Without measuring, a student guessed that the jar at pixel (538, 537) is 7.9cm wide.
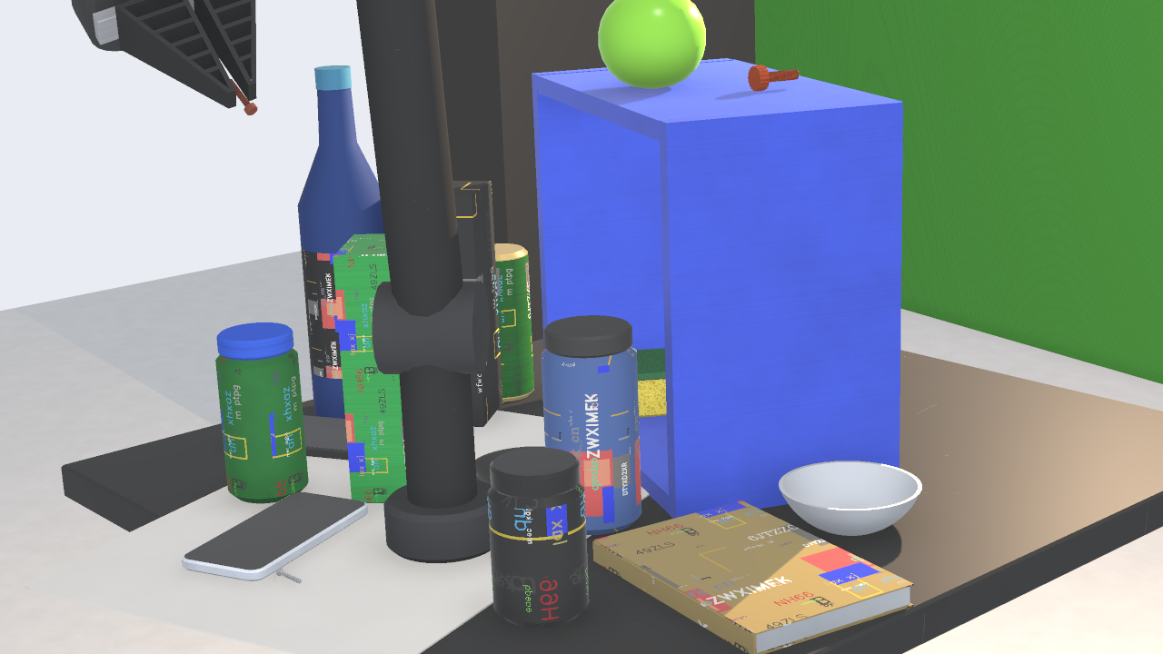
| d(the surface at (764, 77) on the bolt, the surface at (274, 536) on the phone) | 49.5cm |
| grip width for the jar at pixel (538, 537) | 5.9cm |
